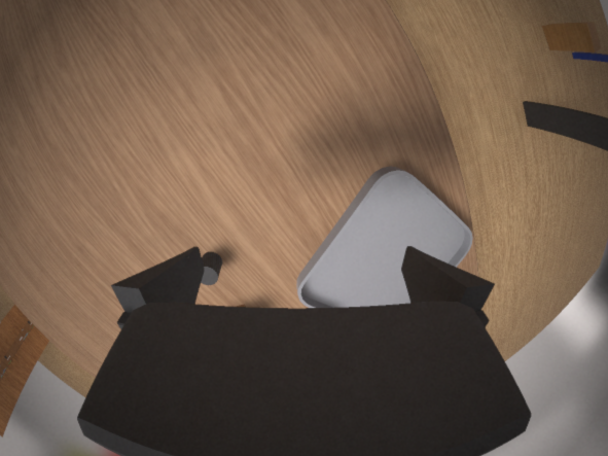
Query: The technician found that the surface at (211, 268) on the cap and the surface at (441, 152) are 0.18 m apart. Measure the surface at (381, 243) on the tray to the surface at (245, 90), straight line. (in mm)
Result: It comes to 141 mm.
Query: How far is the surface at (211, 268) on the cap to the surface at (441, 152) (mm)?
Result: 180 mm, going by the figure you gave.
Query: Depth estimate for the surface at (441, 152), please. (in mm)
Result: It's 155 mm away.
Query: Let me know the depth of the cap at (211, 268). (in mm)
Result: Depth: 155 mm.
